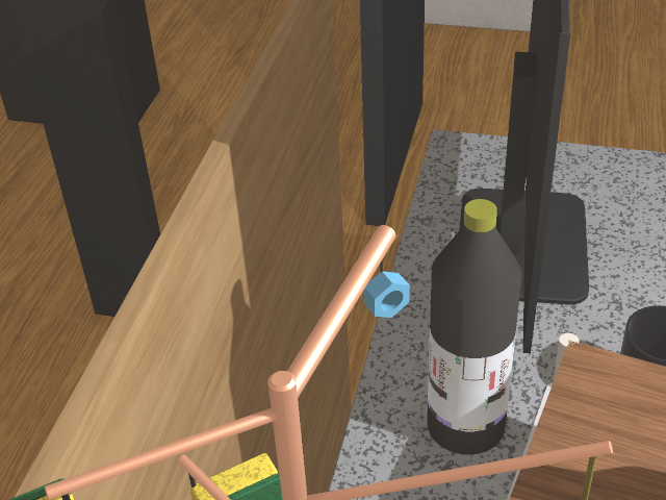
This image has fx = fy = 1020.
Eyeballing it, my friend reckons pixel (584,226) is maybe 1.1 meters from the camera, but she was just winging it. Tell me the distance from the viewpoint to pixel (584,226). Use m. 1.389
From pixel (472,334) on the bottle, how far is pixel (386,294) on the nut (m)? 0.379
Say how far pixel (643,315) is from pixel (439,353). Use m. 0.249
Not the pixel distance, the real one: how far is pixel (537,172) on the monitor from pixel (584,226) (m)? 0.38
